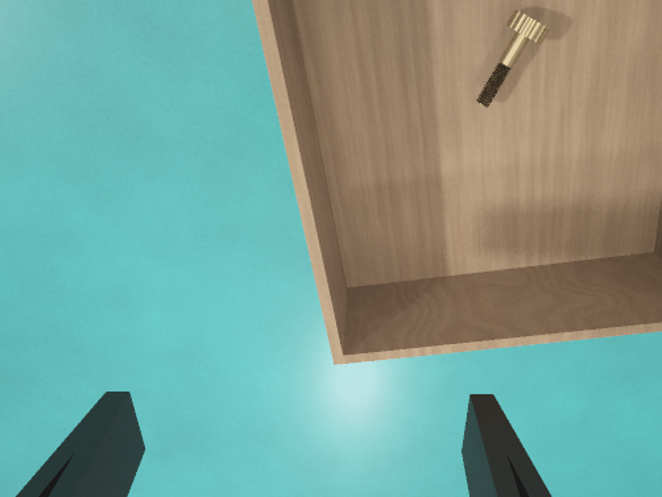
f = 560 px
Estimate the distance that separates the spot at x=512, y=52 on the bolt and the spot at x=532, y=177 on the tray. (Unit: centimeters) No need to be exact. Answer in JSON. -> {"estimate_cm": 4}
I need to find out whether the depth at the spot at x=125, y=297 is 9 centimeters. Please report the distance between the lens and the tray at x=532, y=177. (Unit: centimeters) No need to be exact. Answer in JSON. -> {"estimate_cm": 16}
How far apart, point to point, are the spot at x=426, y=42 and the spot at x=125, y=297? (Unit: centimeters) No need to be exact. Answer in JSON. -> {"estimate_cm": 12}
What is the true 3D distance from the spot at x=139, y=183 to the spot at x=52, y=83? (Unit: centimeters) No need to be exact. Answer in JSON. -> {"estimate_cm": 3}
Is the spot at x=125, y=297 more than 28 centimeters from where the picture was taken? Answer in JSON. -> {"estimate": false}
